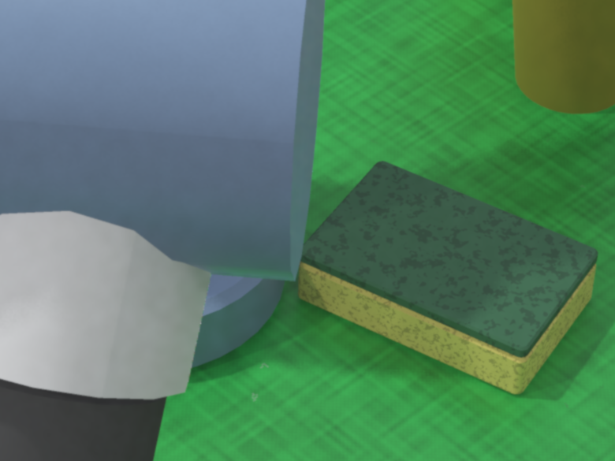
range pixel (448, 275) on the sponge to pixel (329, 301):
5.2 cm
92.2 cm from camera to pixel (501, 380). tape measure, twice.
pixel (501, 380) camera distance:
92.2 cm
